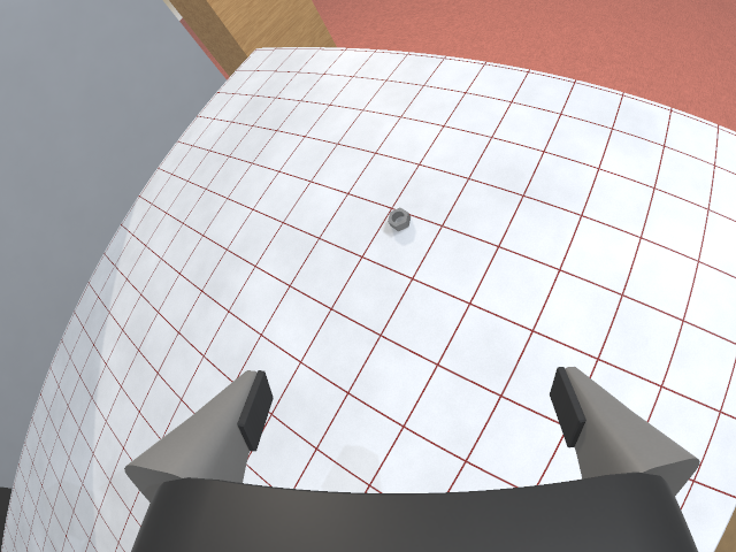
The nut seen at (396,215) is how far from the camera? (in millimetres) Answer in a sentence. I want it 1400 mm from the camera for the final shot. In camera coordinates, the nut seen at (396,215) has a depth of 266 mm.
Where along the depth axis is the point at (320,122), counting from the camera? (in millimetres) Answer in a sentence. The camera sees the point at (320,122) at a depth of 342 mm.
